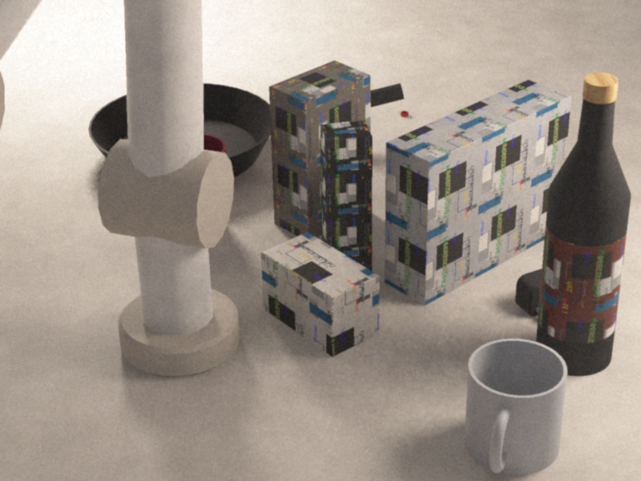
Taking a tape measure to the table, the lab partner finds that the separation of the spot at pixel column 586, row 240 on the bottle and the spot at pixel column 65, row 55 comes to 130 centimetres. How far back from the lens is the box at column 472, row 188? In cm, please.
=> 174.4
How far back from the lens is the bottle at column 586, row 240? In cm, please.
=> 153.6
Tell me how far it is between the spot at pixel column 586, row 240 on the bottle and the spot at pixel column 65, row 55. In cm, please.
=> 130
